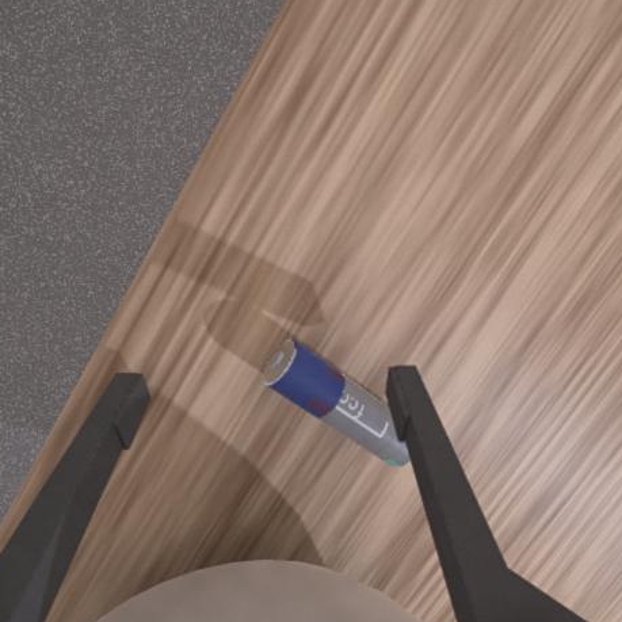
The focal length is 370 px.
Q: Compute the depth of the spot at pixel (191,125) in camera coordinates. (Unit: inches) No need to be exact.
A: The distance between the lens and the spot at pixel (191,125) is 30 inches.
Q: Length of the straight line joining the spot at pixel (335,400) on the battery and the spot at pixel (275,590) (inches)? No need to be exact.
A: Measured point to point, the spot at pixel (335,400) on the battery and the spot at pixel (275,590) are 2 inches apart.
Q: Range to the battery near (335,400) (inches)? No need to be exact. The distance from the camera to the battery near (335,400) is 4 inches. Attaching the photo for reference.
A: The z-distance from the camera to the battery near (335,400) is 4 inches.
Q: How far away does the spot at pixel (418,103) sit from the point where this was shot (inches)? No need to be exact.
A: Measured from the camera, the spot at pixel (418,103) is 4 inches away.
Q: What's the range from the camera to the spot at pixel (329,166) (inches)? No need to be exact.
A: The range from the camera to the spot at pixel (329,166) is 4 inches.
